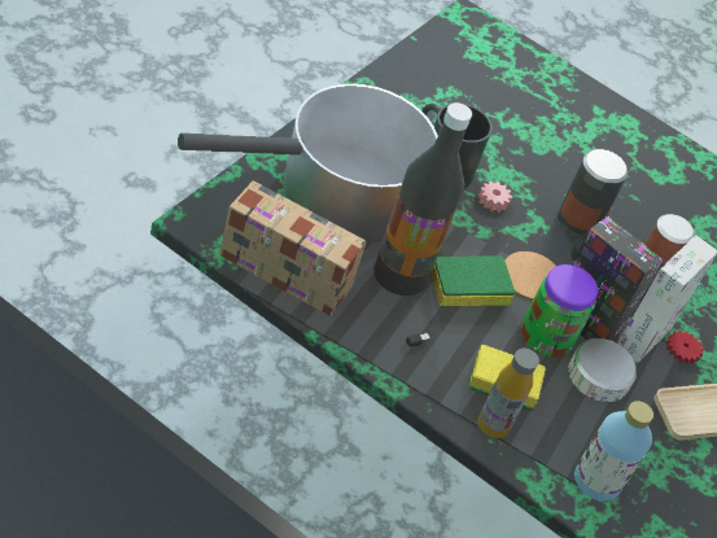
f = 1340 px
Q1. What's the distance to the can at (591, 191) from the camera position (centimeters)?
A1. Somewhere near 188 cm.

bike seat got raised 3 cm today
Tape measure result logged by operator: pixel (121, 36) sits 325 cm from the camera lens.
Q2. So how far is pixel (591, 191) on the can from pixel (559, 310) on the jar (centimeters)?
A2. Straight line: 26 cm.

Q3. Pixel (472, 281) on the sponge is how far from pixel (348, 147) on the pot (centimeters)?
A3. Straight line: 33 cm.

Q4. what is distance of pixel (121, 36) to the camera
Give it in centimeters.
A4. 325 cm, going by the figure you gave.

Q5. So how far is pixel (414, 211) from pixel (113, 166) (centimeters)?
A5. Straight line: 130 cm.

